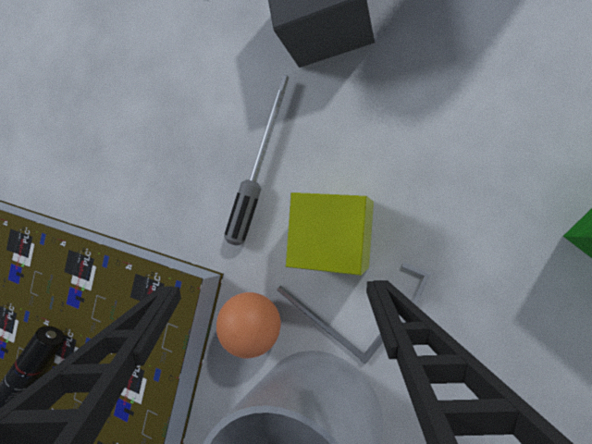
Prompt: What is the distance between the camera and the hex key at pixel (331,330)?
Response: It's roughly 0.232 metres from the lens.

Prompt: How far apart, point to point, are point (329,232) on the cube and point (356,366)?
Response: That's roughly 0.094 metres.

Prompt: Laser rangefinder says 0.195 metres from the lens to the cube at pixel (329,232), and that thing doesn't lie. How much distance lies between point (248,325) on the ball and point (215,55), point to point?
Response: I get 0.188 metres.

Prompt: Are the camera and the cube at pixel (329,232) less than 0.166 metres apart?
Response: nope

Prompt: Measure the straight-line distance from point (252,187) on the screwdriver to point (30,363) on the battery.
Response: Straight line: 0.192 metres.

